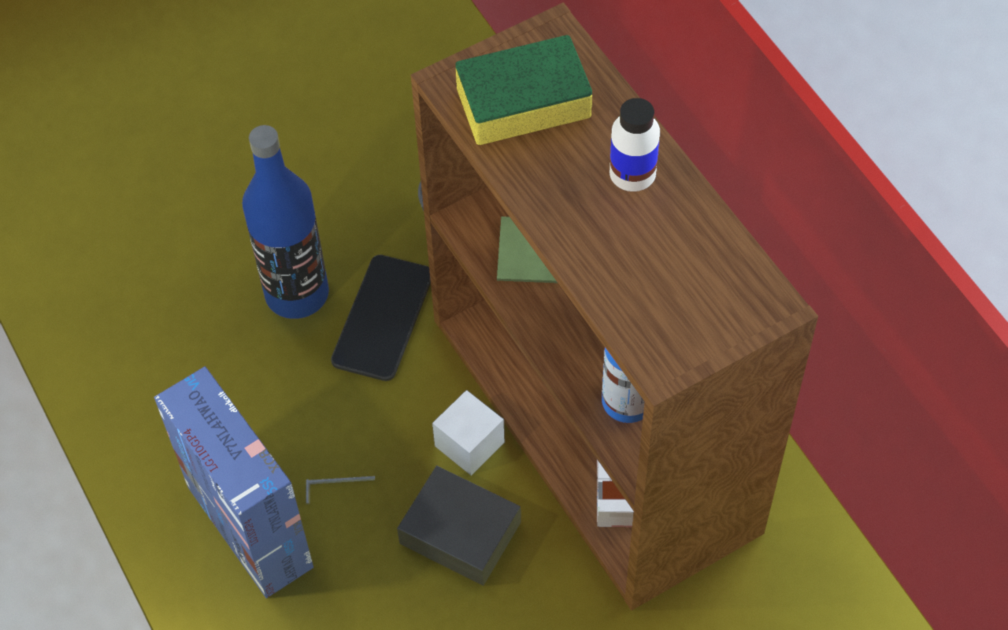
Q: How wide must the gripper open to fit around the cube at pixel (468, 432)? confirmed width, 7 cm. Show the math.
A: True size: about 7.0 cm (as stated)
So the width is 7.0 cm.
